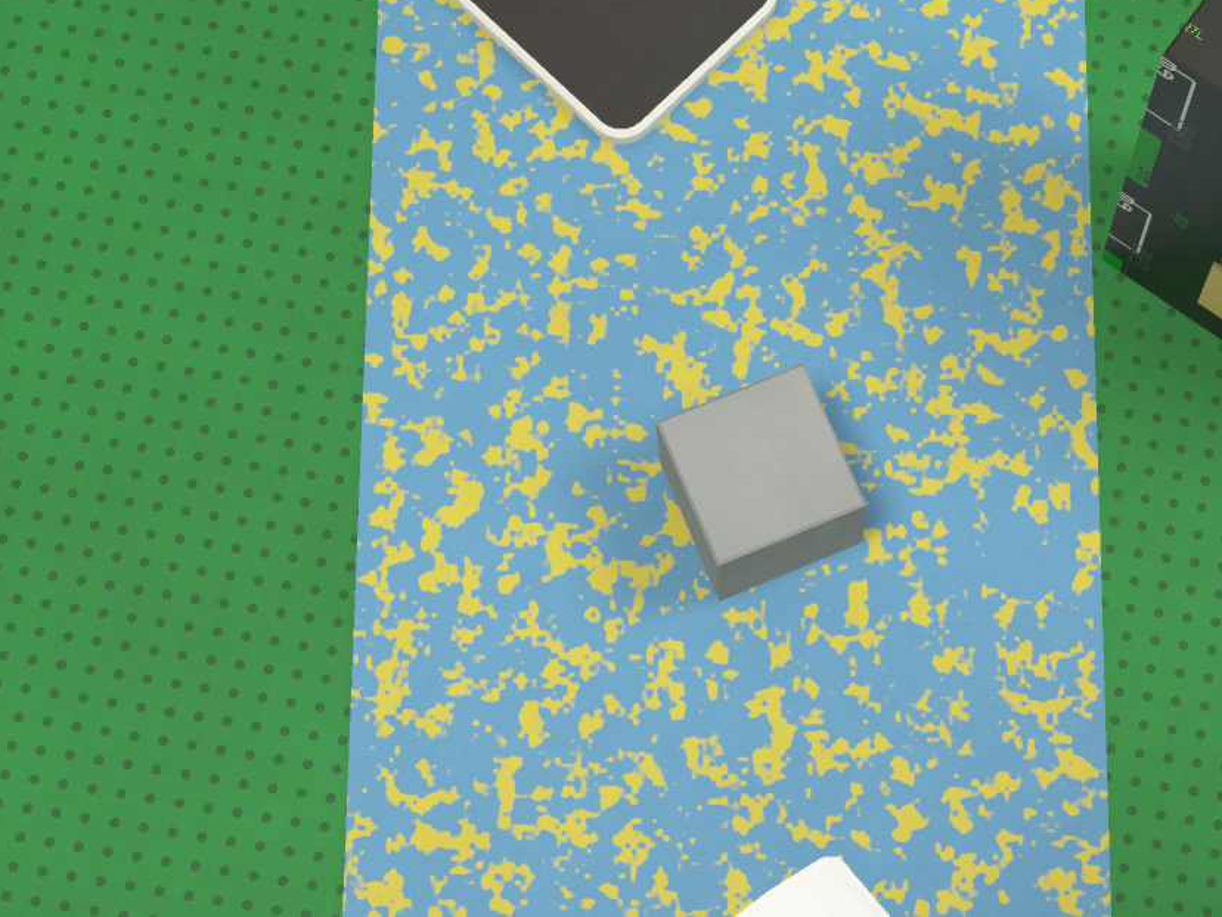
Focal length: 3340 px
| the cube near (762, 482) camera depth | 89.9 centimeters |
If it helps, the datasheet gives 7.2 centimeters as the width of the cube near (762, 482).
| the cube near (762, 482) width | 7.2 centimeters |
